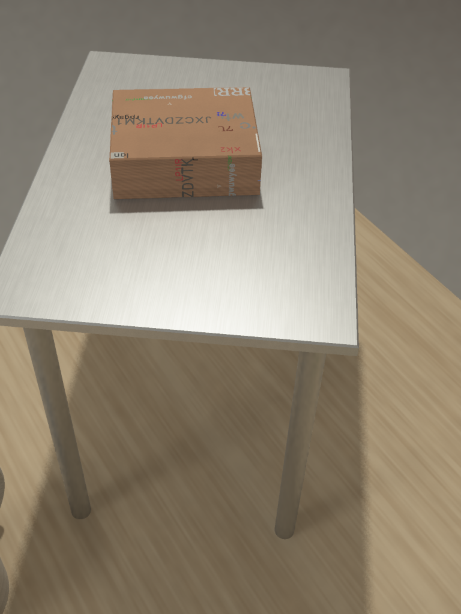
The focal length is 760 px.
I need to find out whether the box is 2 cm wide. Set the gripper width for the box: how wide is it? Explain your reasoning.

Depth ≈ 43.0 cm
Endpoints: (110, 144), (259, 141)
Size in the image = √((259 - 110)² + (144 - 141)²) = 149 px
Actual size = depth · size in the image / focal length = 43.0 · 149 / 760 = 8.4 cm
